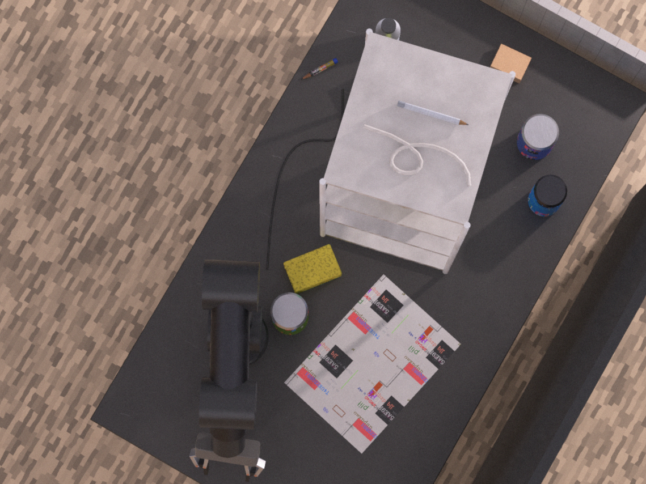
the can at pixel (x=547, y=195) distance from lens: 3.9 metres
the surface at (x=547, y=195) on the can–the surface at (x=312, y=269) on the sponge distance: 0.49 metres
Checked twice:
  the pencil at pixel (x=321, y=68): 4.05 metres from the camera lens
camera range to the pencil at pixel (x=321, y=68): 4.05 metres
